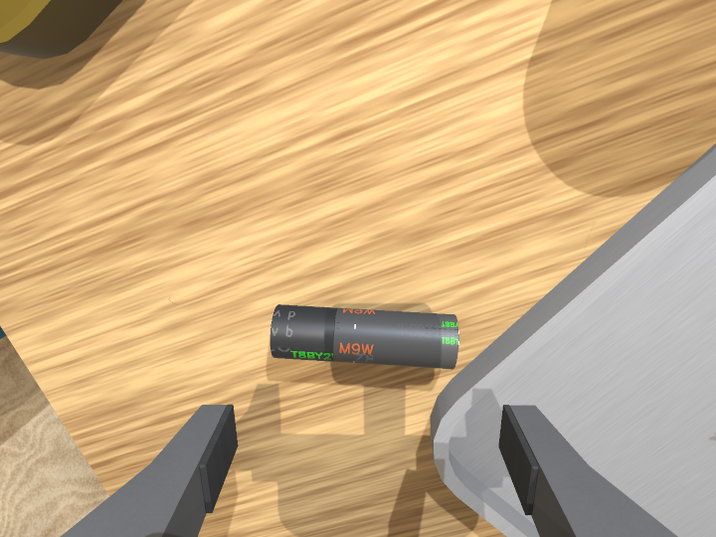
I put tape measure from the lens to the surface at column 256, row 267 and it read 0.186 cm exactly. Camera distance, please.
That 0.186 cm doesn't fit this picture. I'd estimate 0.186 m.
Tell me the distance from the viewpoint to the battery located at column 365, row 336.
It's about 0.17 m away.
